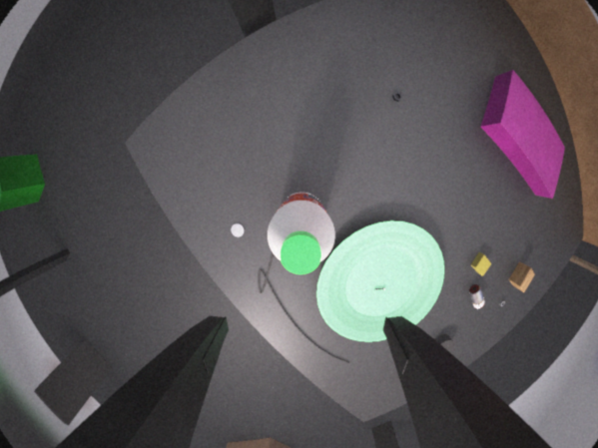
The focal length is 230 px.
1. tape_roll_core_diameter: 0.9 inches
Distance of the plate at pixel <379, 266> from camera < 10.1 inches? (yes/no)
No.
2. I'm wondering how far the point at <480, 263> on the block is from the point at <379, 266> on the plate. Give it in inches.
8.2
